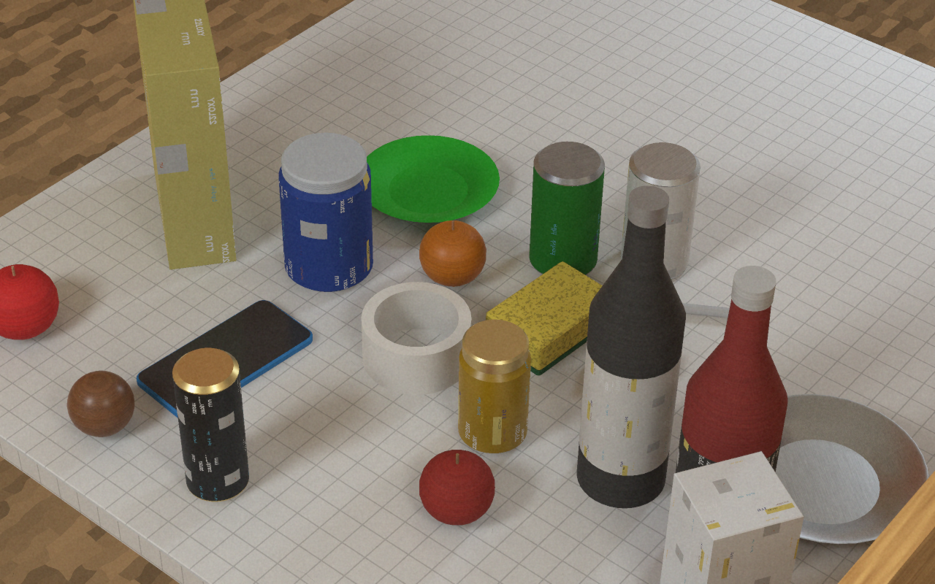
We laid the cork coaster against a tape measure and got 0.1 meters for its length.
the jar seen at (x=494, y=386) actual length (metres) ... 0.1
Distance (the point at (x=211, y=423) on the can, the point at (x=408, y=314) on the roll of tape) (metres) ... 0.3
